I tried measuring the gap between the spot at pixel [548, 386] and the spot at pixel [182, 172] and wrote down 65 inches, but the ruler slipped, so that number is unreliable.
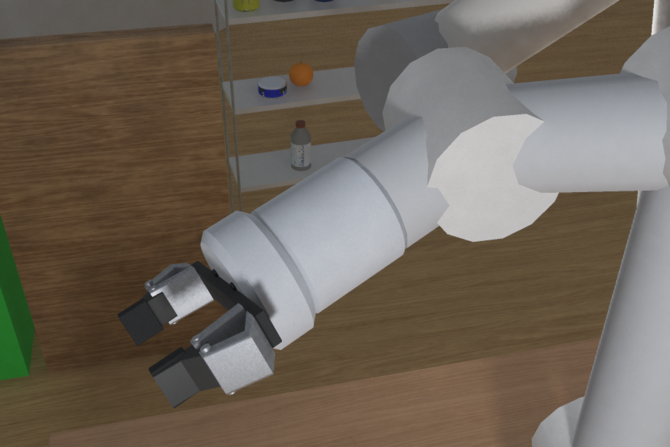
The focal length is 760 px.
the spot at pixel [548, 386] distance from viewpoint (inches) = 33.5
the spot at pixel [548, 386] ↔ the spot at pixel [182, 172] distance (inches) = 46.5
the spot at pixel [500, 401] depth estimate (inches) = 32.8
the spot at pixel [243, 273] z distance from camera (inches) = 13.9
